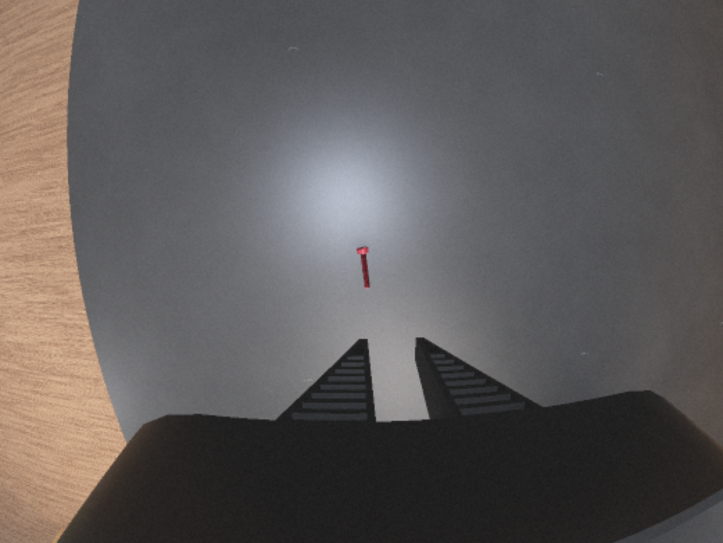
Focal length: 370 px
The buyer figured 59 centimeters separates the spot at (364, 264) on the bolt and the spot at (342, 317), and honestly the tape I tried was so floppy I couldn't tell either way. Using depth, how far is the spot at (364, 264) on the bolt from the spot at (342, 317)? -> 4 centimeters.
